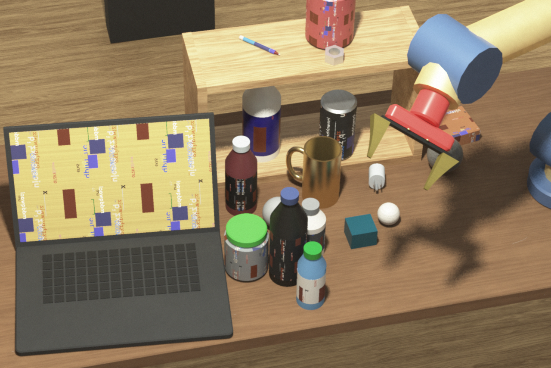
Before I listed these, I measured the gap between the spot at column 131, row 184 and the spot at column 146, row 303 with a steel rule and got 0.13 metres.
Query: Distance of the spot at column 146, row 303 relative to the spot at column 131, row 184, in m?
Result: 0.13 metres
